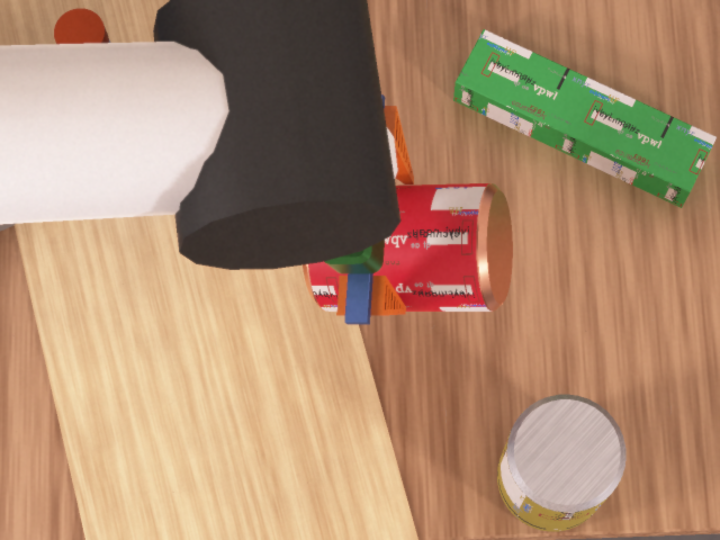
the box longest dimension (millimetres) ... 179
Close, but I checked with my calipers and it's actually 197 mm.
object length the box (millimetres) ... 197
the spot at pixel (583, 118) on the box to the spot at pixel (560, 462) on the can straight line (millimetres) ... 290
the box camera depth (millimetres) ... 1323
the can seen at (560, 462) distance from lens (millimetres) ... 1174
